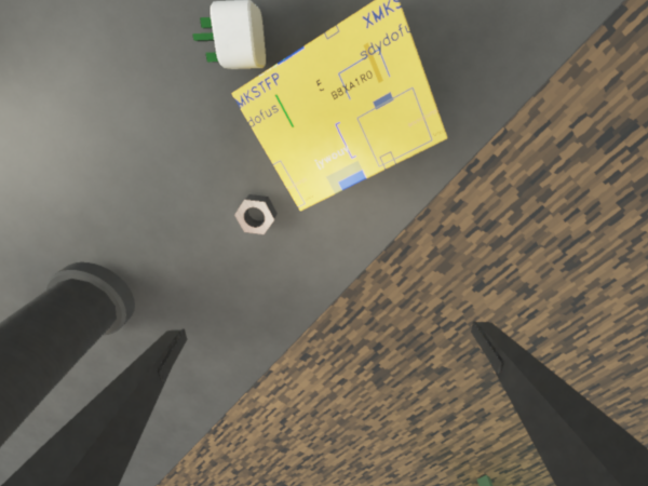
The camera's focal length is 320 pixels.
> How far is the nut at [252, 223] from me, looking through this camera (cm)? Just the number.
30.9
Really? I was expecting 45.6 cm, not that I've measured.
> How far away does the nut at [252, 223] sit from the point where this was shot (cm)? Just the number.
30.9
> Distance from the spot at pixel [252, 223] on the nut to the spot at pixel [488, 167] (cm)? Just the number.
109.6
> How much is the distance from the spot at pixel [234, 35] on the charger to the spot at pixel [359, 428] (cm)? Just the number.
201.5
